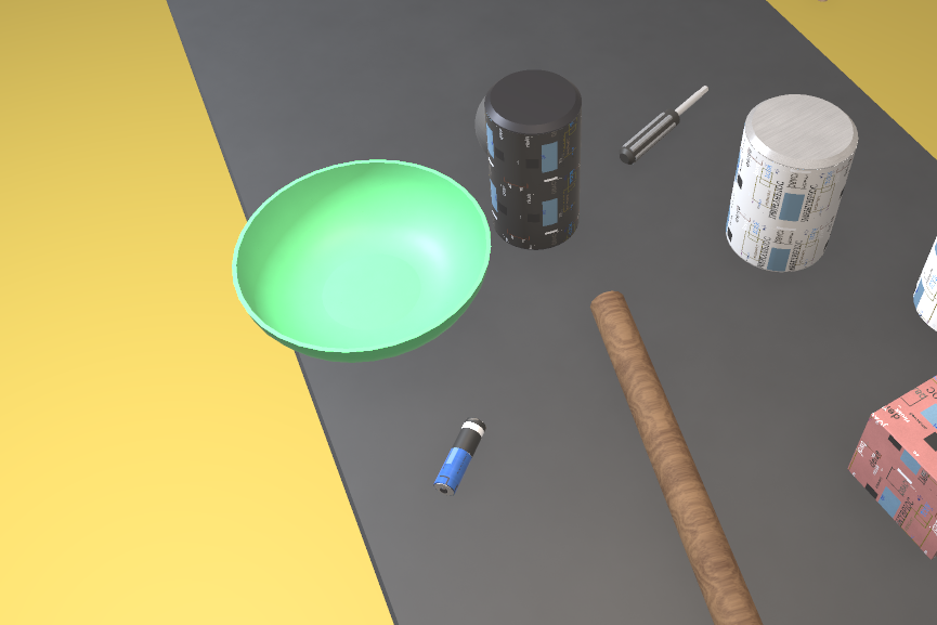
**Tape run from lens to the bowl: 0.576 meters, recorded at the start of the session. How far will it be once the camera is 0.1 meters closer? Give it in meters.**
0.476

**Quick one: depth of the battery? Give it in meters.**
0.481

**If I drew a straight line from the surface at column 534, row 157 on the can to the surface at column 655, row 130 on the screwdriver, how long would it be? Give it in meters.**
0.134

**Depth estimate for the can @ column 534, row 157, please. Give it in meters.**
0.523

